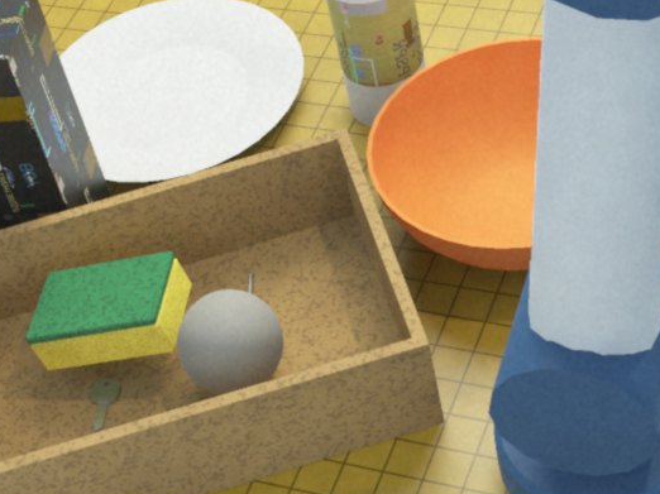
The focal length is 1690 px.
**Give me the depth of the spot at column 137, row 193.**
110.6cm

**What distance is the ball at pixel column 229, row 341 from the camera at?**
102.1cm

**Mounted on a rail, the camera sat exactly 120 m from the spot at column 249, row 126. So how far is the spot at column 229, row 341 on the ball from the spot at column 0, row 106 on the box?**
21.1cm

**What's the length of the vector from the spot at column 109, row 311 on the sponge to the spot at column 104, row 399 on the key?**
6.6cm

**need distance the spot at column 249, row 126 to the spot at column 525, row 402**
41cm

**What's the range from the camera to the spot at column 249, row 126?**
120 m can't be right. It looks like about 122.8cm.

